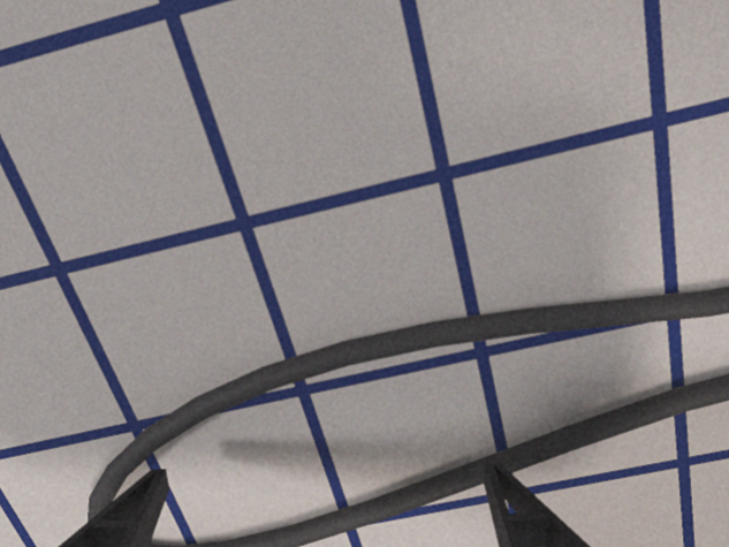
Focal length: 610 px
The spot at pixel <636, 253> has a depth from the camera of 0.11 metres.
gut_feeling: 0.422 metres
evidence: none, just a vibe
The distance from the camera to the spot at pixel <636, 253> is 0.11 metres.
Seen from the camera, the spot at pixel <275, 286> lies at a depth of 0.113 metres.
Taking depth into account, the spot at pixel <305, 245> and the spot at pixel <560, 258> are 0.046 metres apart.
